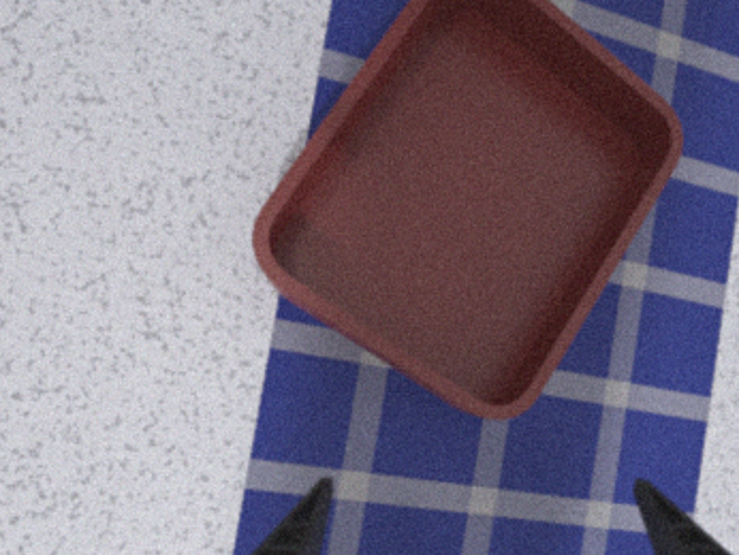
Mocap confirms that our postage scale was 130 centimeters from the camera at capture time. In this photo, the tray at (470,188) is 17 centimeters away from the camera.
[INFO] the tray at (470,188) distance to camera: 17 centimeters.
